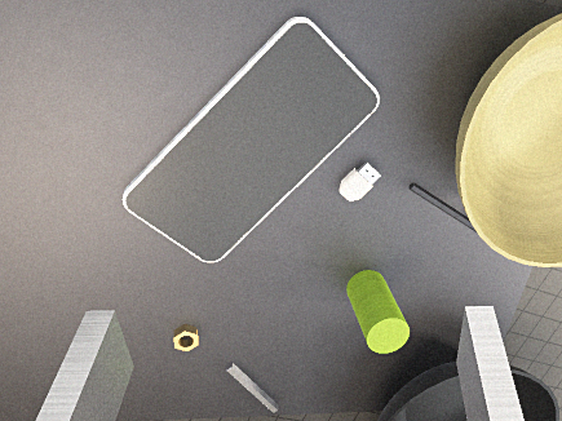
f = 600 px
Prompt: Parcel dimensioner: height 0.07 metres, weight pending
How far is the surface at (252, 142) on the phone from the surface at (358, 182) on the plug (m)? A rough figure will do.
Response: 0.08

